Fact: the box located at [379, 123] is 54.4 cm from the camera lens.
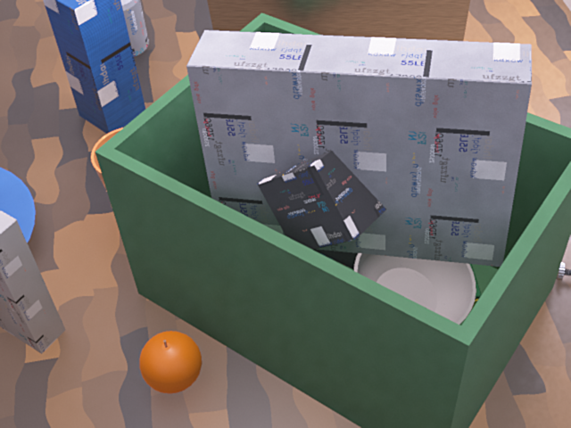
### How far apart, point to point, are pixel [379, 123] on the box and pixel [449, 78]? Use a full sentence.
Measured point to point, pixel [379, 123] on the box and pixel [449, 78] are 5.8 cm apart.

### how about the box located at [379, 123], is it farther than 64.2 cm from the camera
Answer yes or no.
No

